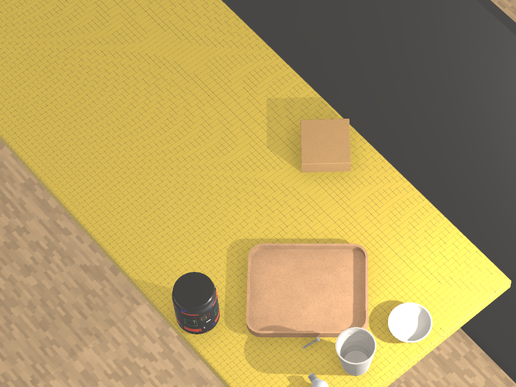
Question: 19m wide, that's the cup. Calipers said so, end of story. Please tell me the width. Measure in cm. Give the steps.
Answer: 19m can't be right, so I'll go by the picture.
Depth ≈ 317.7 cm
Edges: (336, 351), (375, 351)
Size in pixels = 375 - 336 = 39 px
Focal length ≈ 1700 px
Actual size = depth · size in pixels / focal length = 317.7 · 39 / 1700 = 7.3 cm
